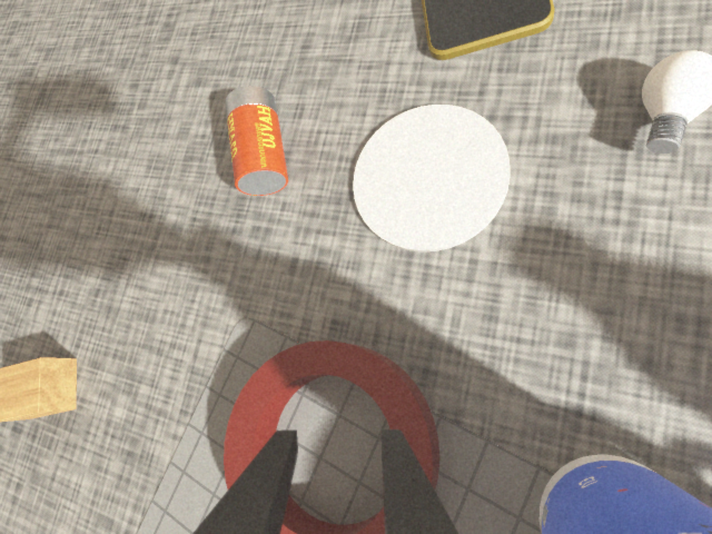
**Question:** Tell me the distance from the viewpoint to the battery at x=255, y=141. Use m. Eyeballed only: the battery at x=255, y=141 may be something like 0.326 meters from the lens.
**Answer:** About 0.263 meters.

